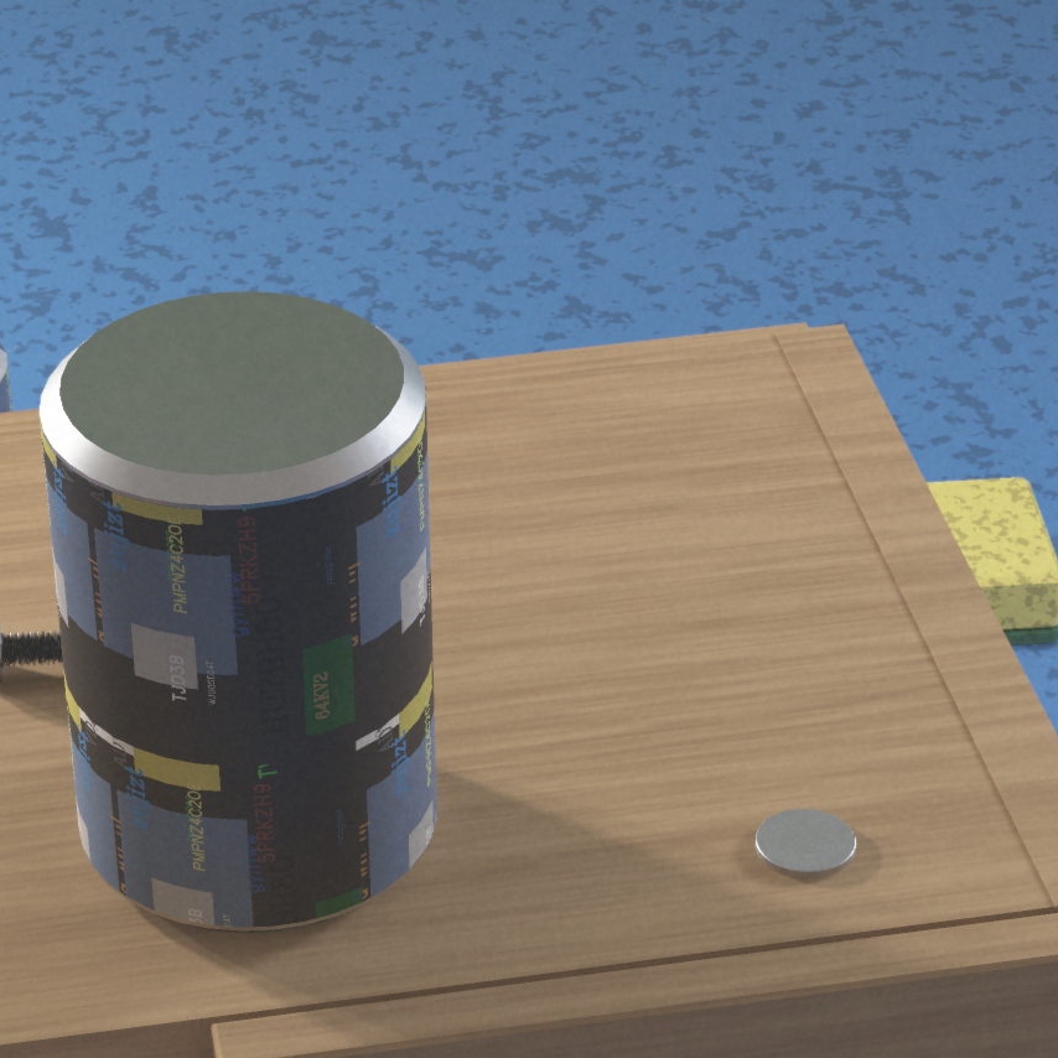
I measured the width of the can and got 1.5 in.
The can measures 1.5 in across.
